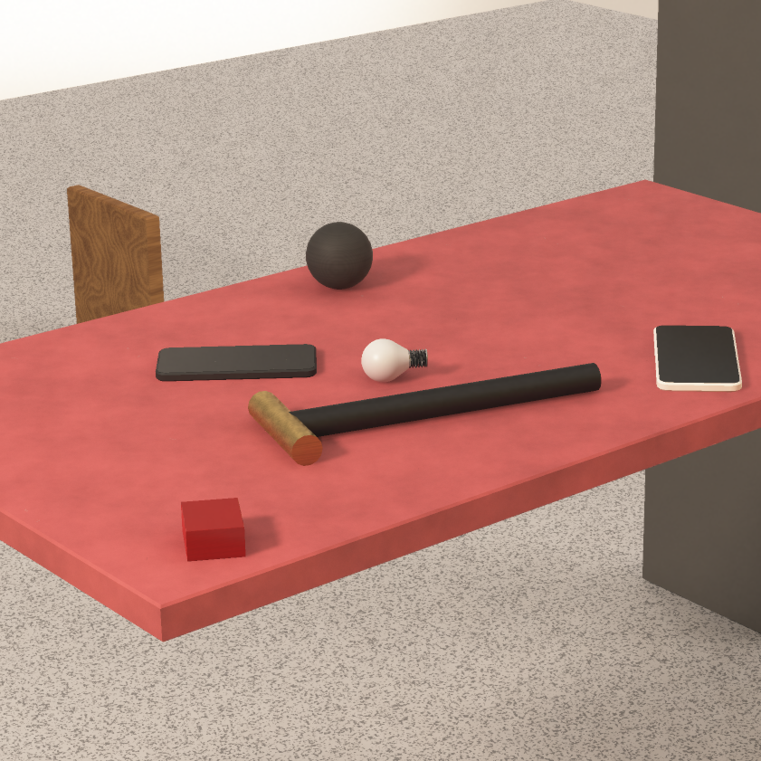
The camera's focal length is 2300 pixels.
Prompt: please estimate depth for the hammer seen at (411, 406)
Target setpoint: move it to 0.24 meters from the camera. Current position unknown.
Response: 1.95 meters

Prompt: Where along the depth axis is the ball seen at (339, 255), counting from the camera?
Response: 2.25 meters

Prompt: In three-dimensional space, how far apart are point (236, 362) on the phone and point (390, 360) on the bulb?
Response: 0.15 meters

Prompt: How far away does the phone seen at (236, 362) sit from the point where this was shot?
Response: 2.08 meters

